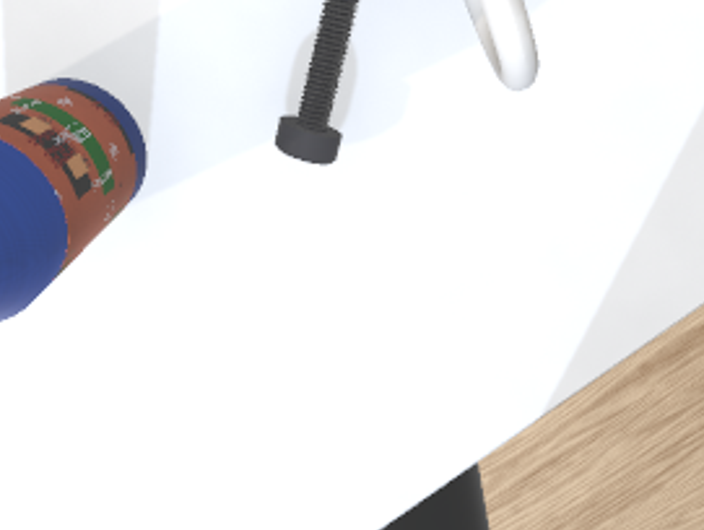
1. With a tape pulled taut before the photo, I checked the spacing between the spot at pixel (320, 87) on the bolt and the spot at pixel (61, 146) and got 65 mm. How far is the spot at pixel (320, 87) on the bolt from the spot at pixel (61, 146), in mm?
65 mm
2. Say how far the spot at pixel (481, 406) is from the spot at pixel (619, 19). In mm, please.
116 mm
